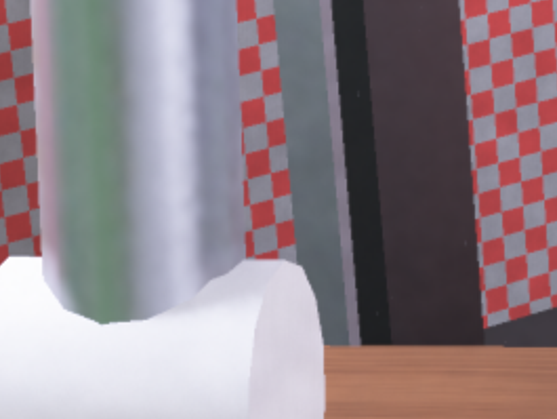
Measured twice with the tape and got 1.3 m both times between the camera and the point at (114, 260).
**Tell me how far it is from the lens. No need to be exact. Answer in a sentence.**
Along the camera's viewing axis, the point at (114, 260) is 1.3 m out.

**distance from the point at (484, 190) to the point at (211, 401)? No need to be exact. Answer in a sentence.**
The Euclidean distance from the point at (484, 190) to the point at (211, 401) measures 3 m.

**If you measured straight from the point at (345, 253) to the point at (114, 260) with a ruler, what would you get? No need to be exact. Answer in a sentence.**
A straight line from the point at (345, 253) to the point at (114, 260) would be 1.3 m long.

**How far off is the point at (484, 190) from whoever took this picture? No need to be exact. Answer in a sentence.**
The camera is separated from the point at (484, 190) by 4.3 m.

